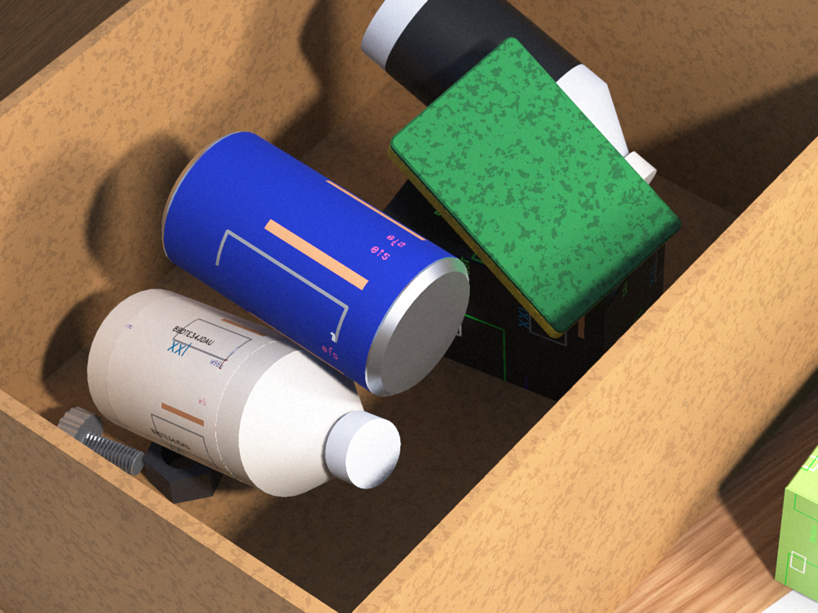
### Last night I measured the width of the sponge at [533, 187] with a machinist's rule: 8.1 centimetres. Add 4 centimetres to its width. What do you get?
That comes to 12.1 centimetres.

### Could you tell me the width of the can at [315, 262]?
6.9 centimetres wide.

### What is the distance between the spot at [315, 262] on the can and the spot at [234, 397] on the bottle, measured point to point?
7.6 centimetres

